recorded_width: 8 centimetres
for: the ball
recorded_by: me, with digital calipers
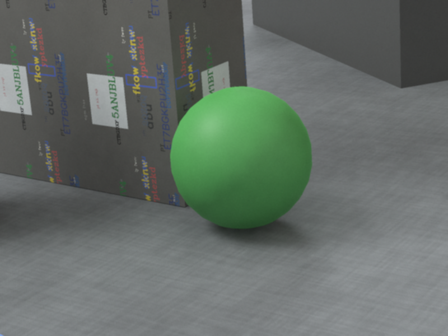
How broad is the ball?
8 centimetres

